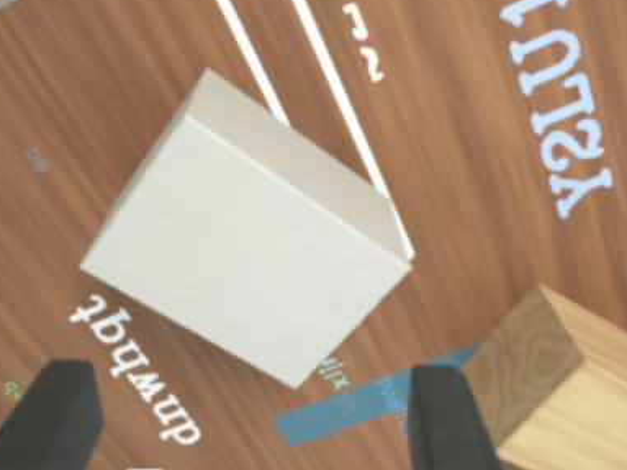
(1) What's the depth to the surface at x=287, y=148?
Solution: Maybe 7.8 inches.
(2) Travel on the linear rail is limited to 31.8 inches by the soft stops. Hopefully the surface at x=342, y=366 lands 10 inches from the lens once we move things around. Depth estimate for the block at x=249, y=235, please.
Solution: Close to 7.1 inches.
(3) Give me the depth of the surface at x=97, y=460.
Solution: 11.3 inches or so.
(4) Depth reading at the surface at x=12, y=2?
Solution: I'd estimate 7.7 inches.
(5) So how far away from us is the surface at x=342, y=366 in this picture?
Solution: 10.5 inches.
